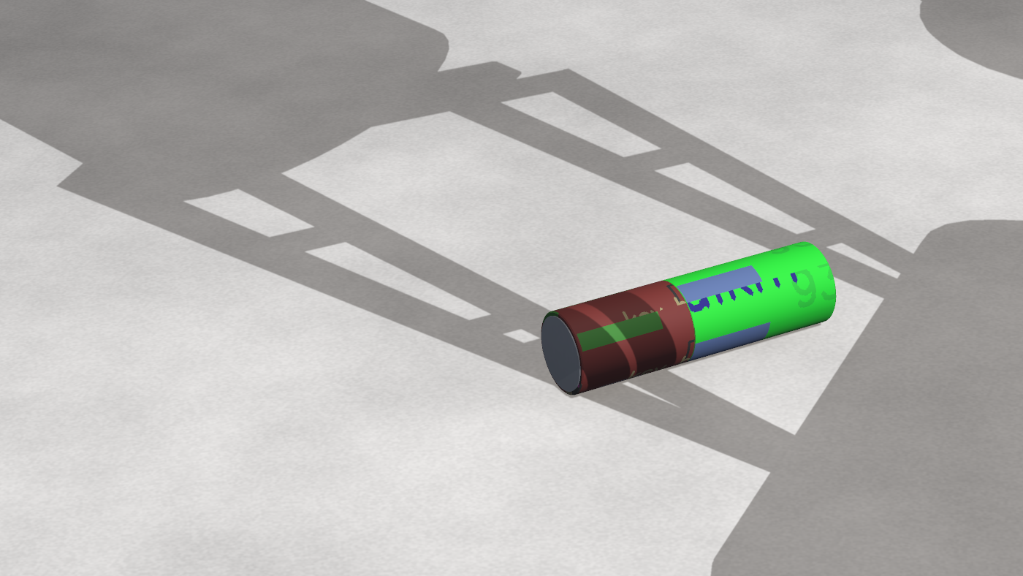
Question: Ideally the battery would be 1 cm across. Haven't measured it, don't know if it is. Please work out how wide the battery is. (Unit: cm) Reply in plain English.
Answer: Somewhere near 1.4 centimetres.

